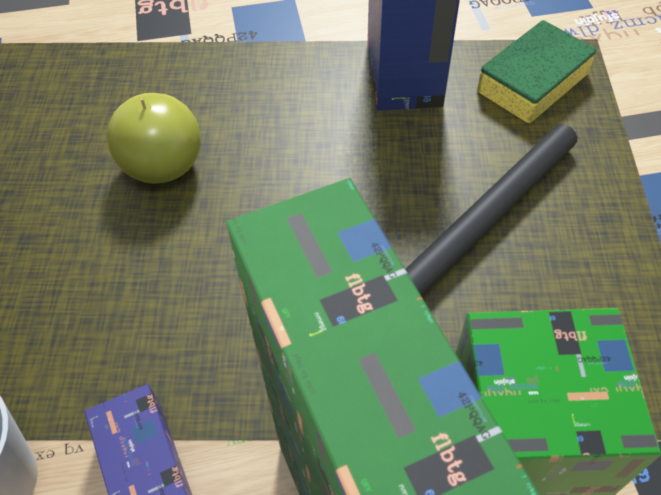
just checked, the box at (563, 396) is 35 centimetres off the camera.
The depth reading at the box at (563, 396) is 35 centimetres.
